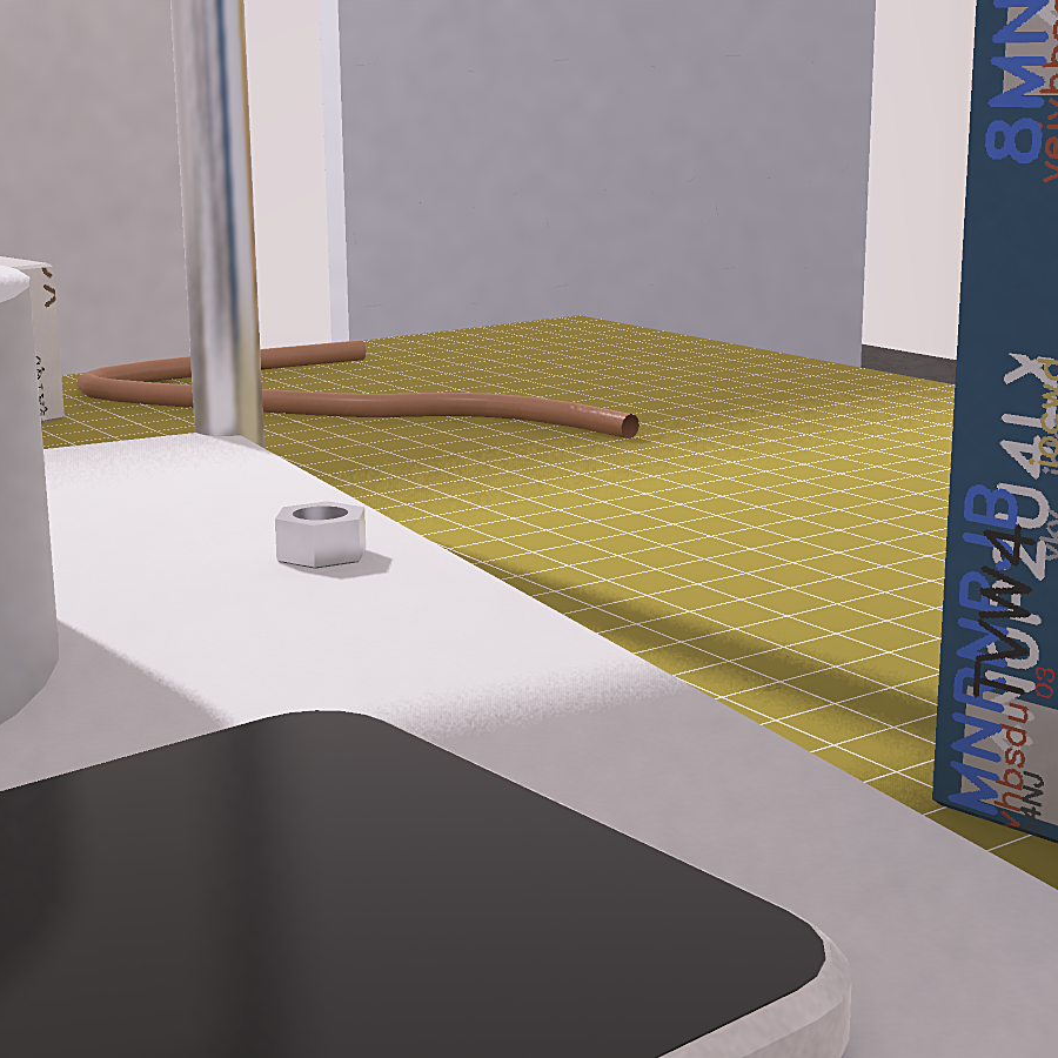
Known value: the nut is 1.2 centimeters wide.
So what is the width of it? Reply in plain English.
The nut measures 1.2 centimeters across.
